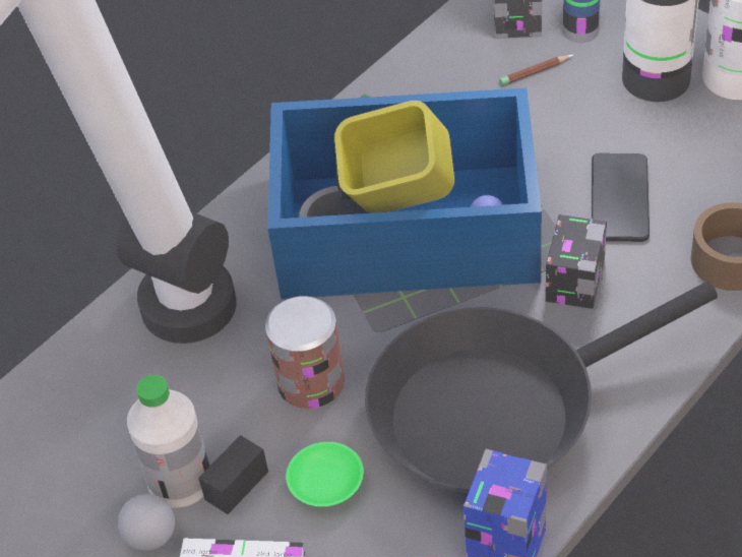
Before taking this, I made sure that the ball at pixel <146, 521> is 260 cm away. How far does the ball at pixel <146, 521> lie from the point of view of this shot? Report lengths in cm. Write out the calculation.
Distance = 260.0 cm (your figure)
There's nothing to calculate: the depth is 260.0 cm.
